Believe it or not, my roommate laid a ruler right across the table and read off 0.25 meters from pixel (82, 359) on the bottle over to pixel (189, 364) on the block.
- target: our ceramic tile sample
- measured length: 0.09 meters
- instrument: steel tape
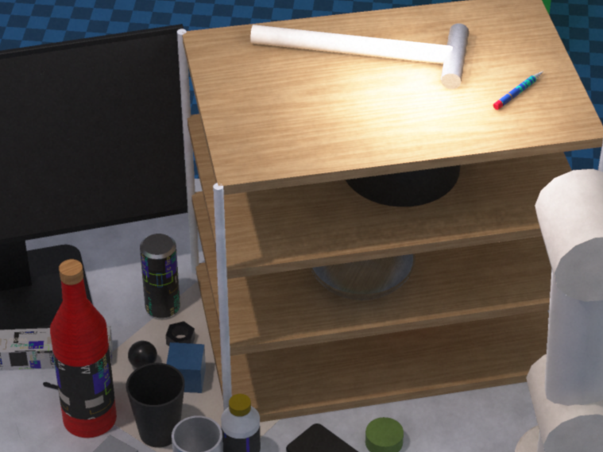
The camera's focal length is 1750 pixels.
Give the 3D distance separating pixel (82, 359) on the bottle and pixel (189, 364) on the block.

The straight-line distance between pixel (82, 359) on the bottle and pixel (189, 364) on the block is 0.25 meters.

